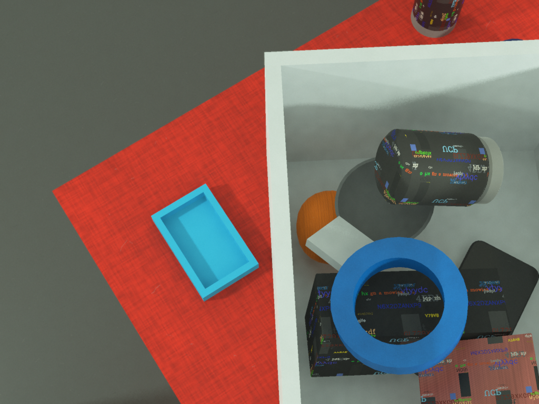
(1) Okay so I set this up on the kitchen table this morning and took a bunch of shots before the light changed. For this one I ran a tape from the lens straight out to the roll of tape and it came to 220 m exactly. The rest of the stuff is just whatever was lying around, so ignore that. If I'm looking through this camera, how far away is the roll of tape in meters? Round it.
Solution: Roughly 0.75 m. The 220 m figure must have the wrong number or unit.
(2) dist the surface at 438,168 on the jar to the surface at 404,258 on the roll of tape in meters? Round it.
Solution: 0.08 m
